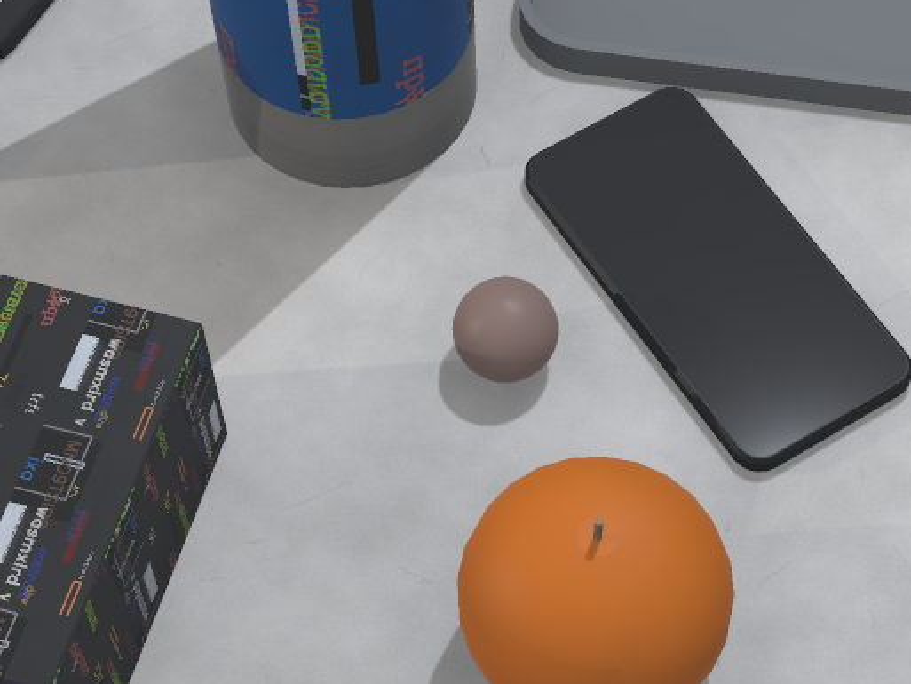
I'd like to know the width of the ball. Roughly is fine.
3 centimetres
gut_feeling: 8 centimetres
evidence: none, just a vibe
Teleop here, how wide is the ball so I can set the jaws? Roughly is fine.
3 centimetres
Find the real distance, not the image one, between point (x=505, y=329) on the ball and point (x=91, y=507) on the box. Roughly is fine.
15 centimetres
